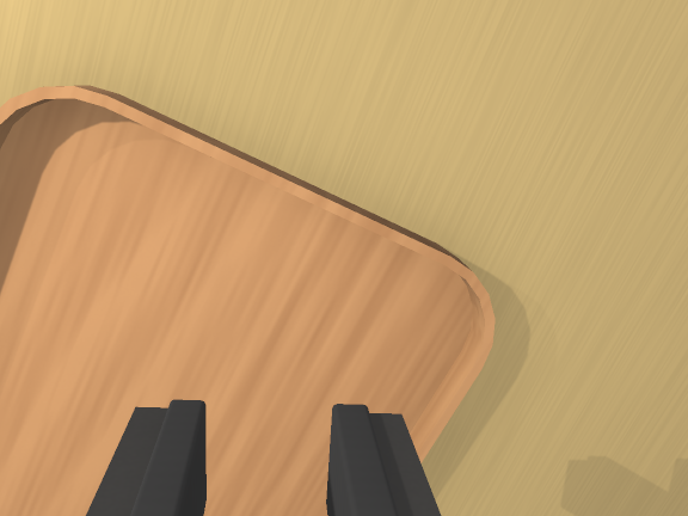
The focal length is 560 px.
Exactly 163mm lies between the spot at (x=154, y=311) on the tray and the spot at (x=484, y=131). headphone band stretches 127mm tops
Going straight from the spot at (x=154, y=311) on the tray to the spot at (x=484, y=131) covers 163mm.
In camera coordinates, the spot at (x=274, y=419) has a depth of 271mm.
